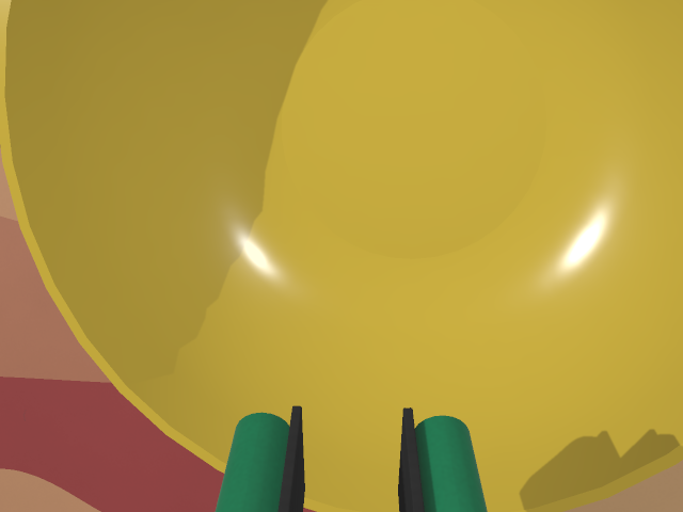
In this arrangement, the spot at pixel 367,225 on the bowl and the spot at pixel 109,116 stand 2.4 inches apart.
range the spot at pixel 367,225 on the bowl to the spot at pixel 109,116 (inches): 2.4
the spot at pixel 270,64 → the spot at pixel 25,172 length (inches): 2.2
